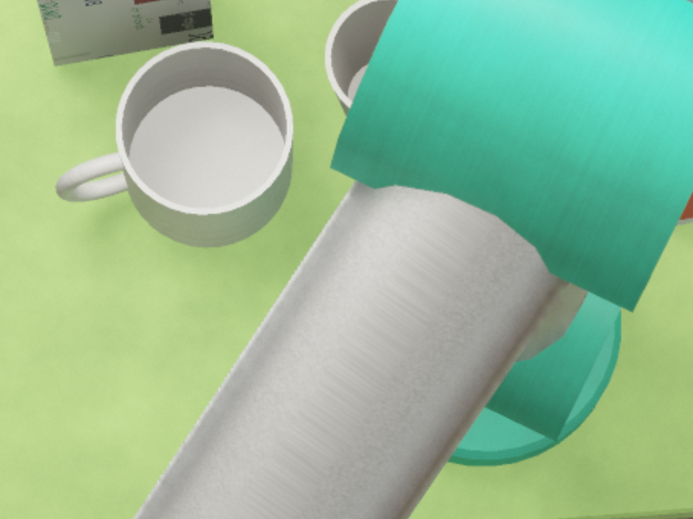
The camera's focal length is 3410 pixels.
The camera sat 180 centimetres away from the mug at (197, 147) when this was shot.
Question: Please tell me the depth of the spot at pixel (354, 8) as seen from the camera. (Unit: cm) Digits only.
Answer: 172.8

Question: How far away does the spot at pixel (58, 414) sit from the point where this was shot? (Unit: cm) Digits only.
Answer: 177.5

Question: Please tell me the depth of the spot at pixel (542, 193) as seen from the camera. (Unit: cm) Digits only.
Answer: 115.2

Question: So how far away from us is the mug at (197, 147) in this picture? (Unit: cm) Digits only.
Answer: 180

